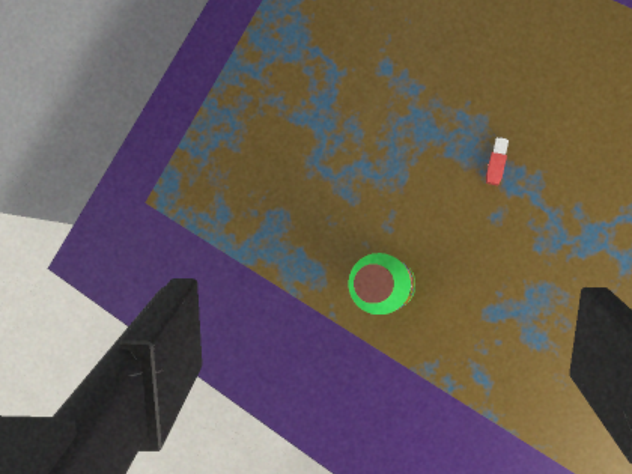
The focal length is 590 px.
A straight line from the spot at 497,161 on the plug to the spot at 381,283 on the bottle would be 0.186 m long.
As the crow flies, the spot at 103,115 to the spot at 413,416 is 0.597 m.
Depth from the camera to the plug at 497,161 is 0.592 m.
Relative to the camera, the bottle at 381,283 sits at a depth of 0.487 m.
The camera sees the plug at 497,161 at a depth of 0.592 m.
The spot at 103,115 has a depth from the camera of 0.924 m.
